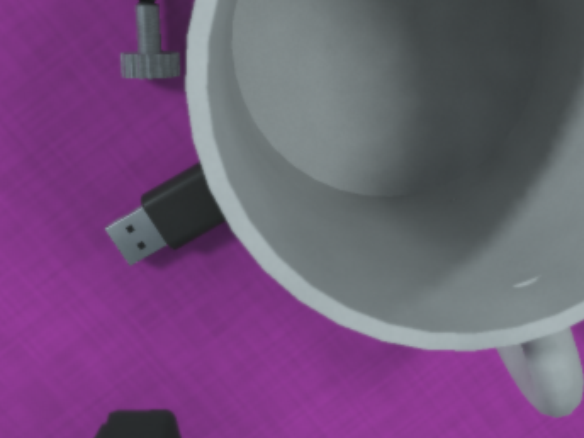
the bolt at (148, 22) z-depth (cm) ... 22
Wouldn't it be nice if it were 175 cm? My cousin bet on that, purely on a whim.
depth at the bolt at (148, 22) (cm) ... 22
